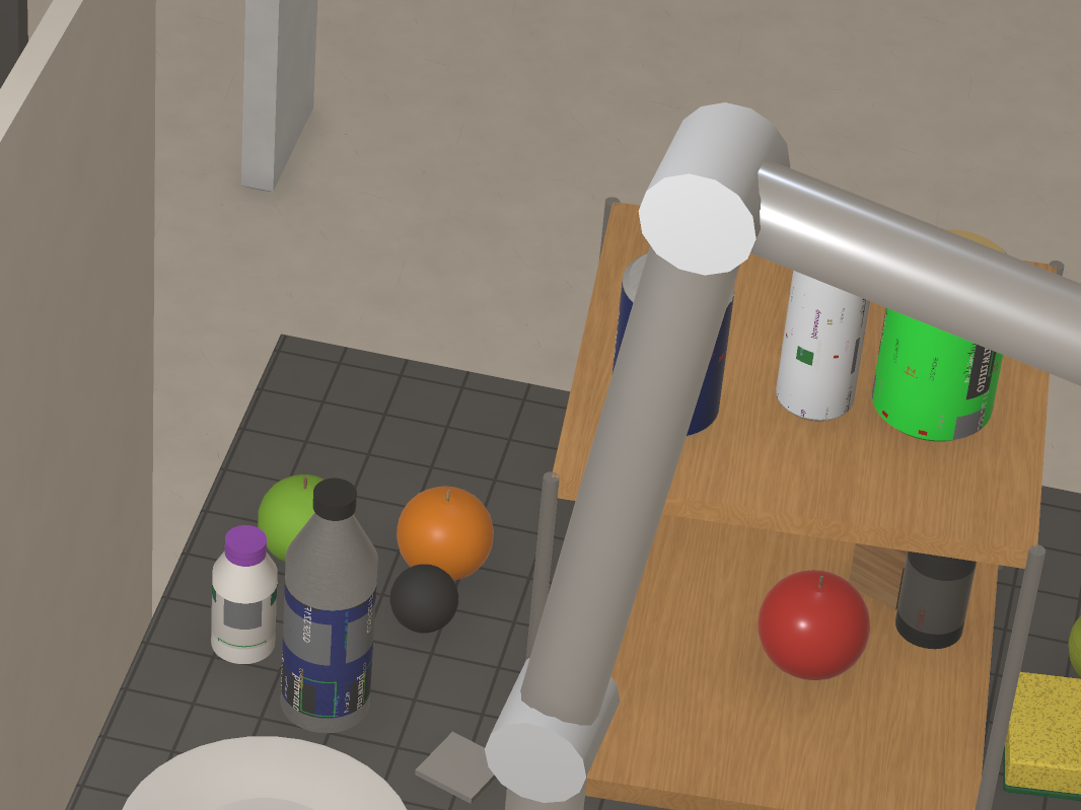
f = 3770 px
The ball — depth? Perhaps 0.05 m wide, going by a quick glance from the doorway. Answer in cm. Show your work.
Actual size: about 4.9 cm
Edge pixels: (390, 598), (457, 598)
Size in pixels = 457 - 390 = 67 px
Distance = focal length * actual size / size in pixels = 3770 * 4.9 / 67 = 275.7 cm
